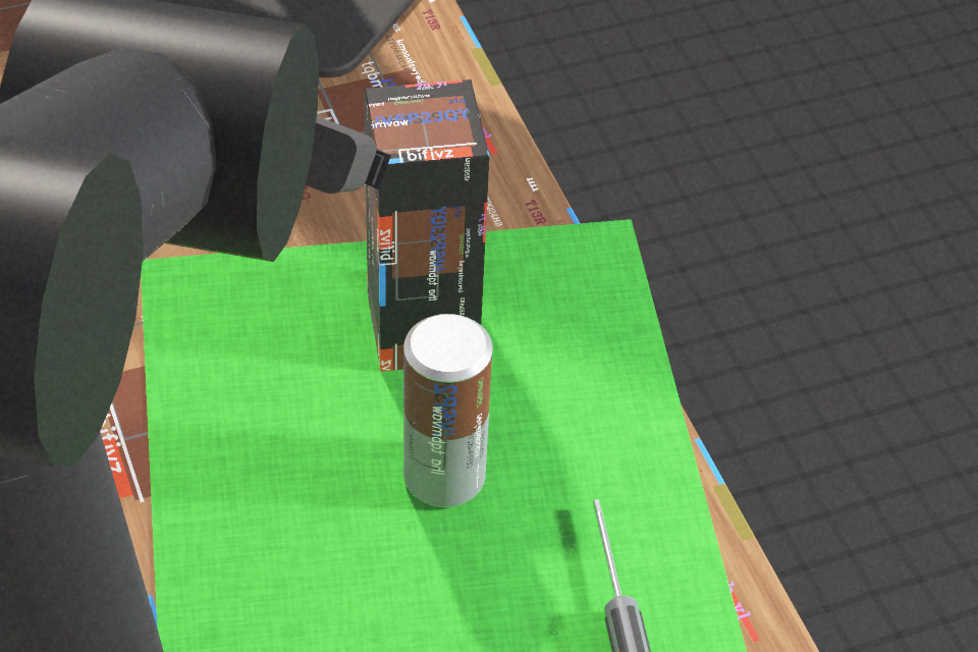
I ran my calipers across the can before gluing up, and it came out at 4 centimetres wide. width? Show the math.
Physical size = 4.0 cm (your figure)
There's nothing to calculate: the width is 4.0 cm.
